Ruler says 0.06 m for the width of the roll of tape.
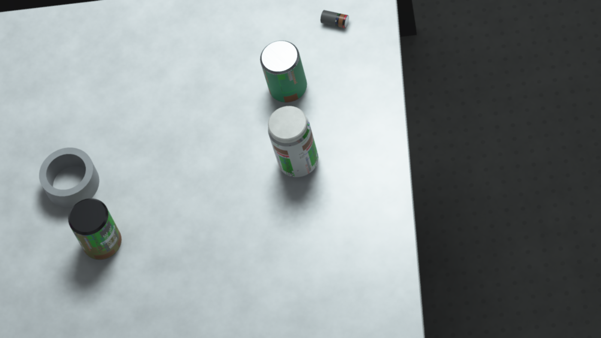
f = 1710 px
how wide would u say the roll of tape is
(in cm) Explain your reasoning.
True span = 6.0 cm (your figure)
So the width is 6.0 cm.
